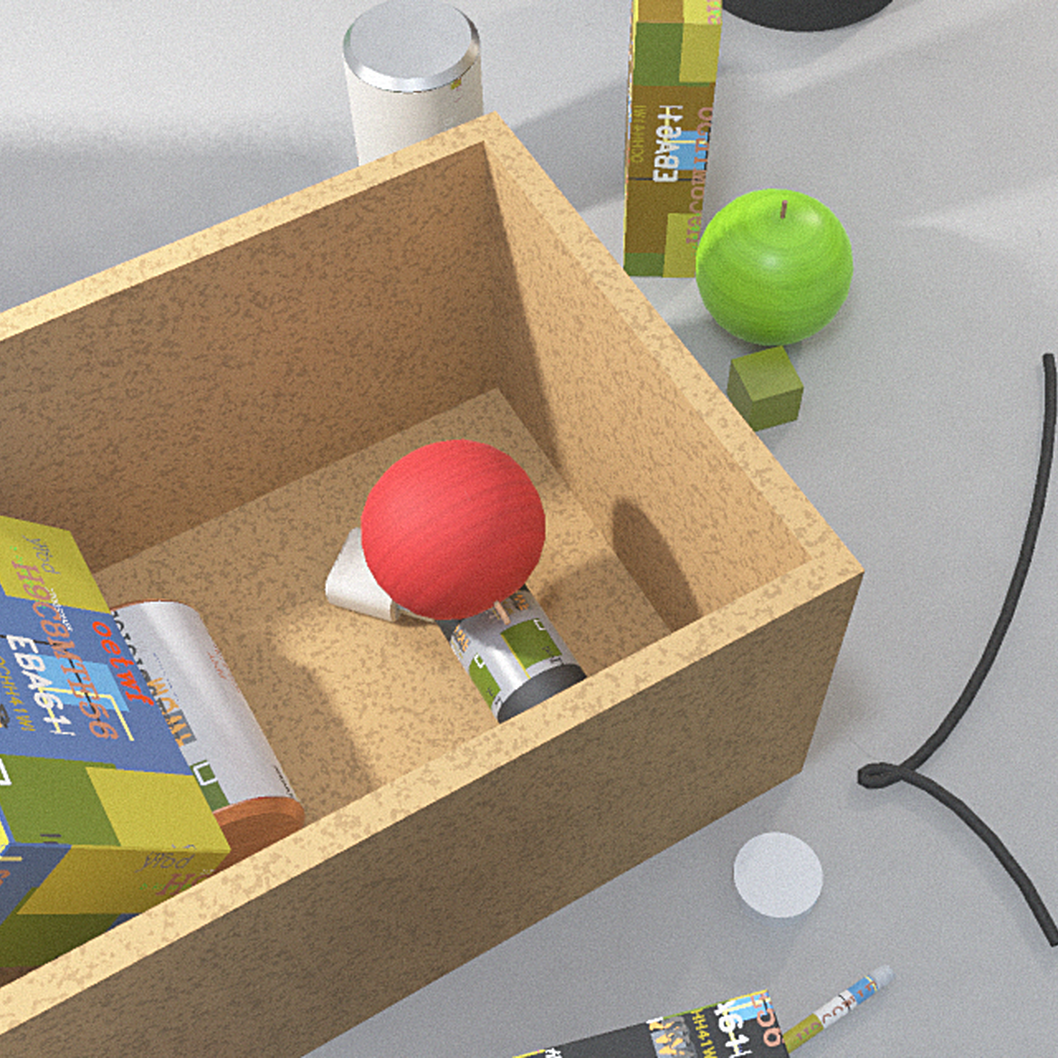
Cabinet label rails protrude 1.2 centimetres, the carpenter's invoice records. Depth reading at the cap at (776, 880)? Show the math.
True span ≈ 3.6 cm
Opposite edges: (735, 859), (815, 899)
Span in the image = √((815 - 735)² + (899 - 859)²) = 89 px
Focal length ≈ 1590 px
Distance = focal length · true span / span in the image = 1590 · 3.6 / 89 = 64.3 cm
